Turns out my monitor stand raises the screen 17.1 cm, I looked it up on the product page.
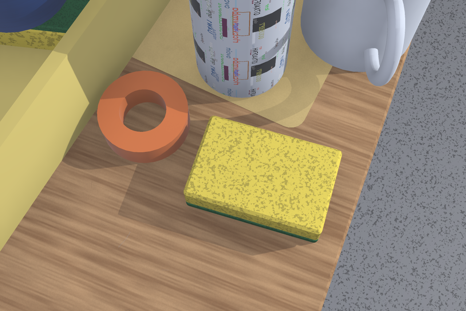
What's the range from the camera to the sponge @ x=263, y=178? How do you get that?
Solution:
Physical size ≈ 8.9 cm
Edge pixels: (194, 159), (330, 197)
Size in pixels = sqrt((330 - 194)^2 + (197 - 159)^2) = 141 px
Focal length ≈ 600 px
Distance = focal length * physical size / size in pixels = 600 * 8.9 / 141 = 37.9 cm
